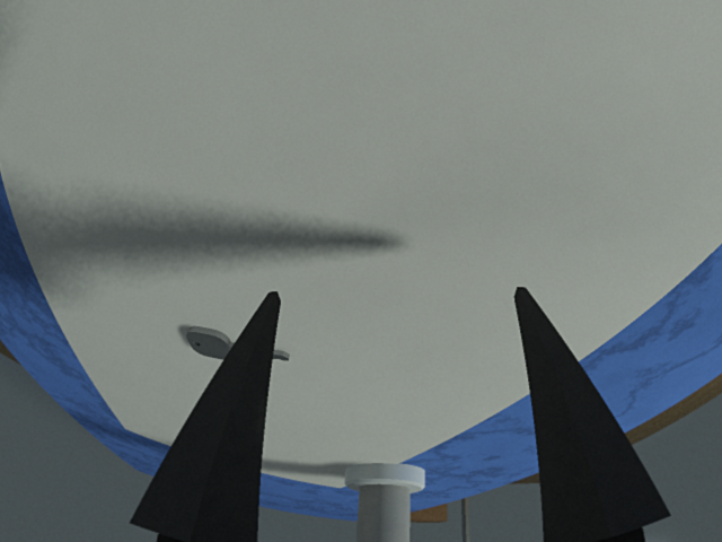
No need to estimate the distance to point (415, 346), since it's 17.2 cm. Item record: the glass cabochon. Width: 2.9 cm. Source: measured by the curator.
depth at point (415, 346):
17.2 cm
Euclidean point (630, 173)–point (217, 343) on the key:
20 cm
